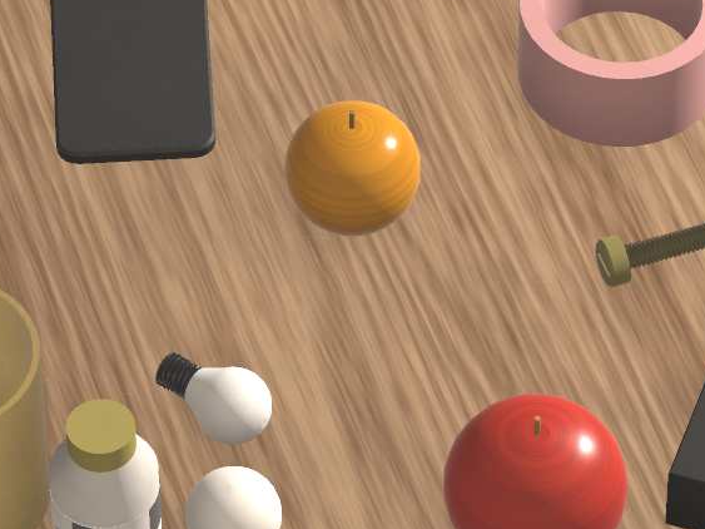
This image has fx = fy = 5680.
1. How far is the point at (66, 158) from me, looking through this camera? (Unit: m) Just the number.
2.67
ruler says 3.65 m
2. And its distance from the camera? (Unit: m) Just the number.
3.65
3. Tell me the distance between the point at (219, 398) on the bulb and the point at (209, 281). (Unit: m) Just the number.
0.14
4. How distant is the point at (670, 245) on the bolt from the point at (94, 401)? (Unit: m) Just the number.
0.43
